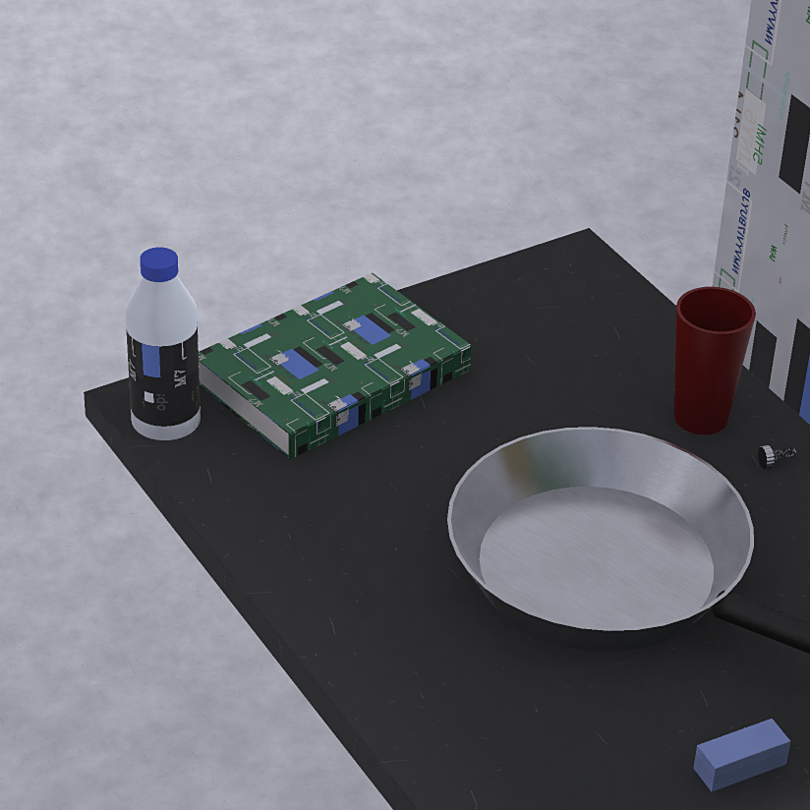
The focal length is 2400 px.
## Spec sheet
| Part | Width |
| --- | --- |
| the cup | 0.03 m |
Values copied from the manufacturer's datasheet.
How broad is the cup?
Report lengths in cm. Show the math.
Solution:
True size = 3.0 cm (your figure)
There's nothing to calculate: the width is 3.0 cm.
